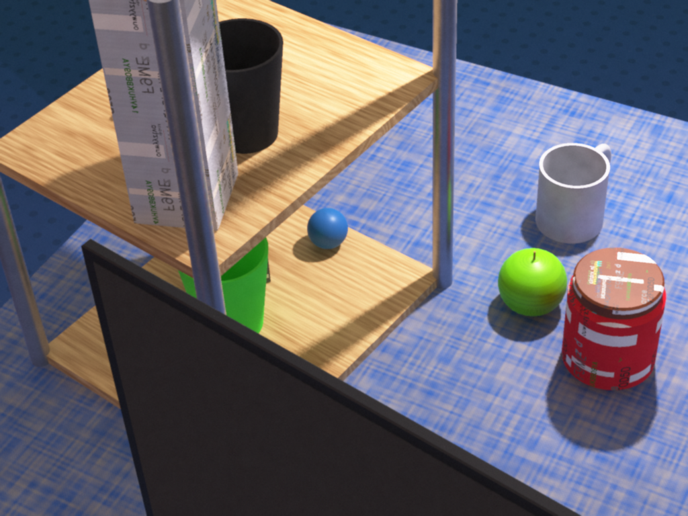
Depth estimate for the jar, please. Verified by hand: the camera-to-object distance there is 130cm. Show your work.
Distance from the camera: about 130.0 cm (given)
Answer: 130.0 cm
